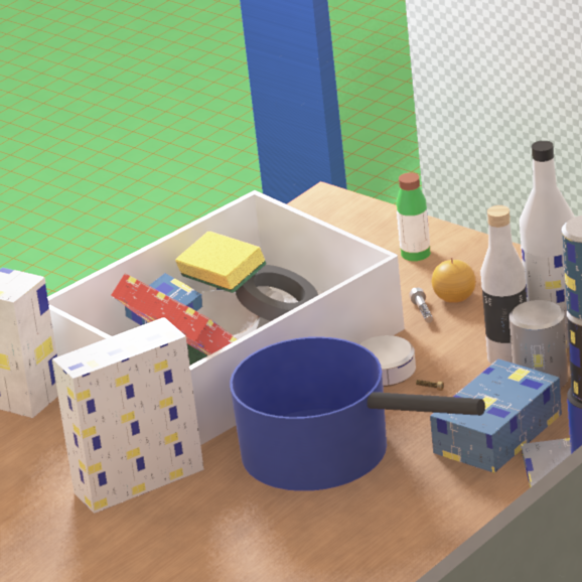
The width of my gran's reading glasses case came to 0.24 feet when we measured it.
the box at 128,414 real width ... 0.6 feet.
